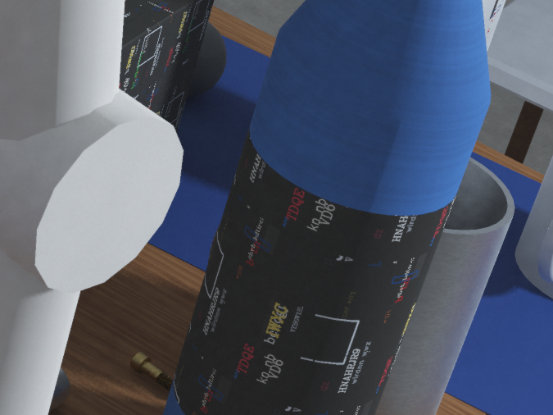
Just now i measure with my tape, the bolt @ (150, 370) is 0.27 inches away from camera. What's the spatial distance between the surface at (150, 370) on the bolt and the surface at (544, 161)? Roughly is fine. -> ~91 inches
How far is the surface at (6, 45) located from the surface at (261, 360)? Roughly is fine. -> ~9 inches
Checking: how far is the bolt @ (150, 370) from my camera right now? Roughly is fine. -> 0.27 inches can't be right. It looks like about 30 inches.
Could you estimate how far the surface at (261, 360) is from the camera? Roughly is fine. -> ~26 inches
